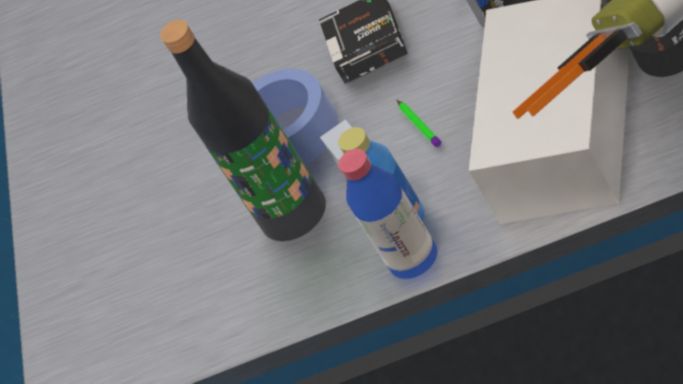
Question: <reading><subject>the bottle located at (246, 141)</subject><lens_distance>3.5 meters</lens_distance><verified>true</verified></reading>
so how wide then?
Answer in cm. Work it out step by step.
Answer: Distance ≈ 350.0 cm (as stated)
Opposite edges: (206, 148), (267, 108)
Apparent size = √((267 − 206)² + (148 − 108)²) = 73 px
Focal length ≈ 3360 px
Real size = distance × apparent size / focal length = 350.0 × 73 / 3360 = 7.6 cm
